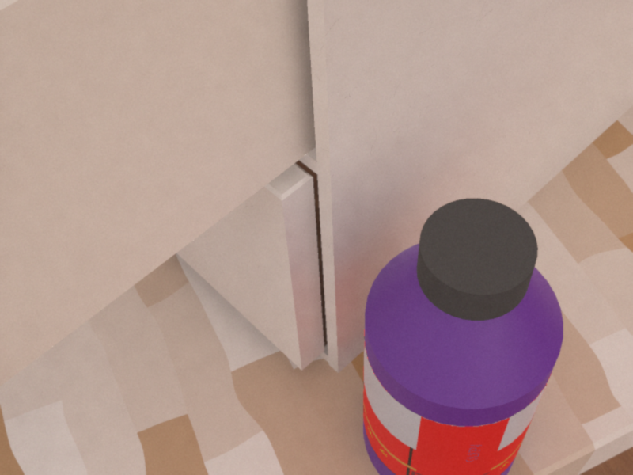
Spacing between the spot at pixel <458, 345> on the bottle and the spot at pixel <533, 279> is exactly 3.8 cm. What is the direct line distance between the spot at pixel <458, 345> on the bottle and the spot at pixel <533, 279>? 3.8 cm
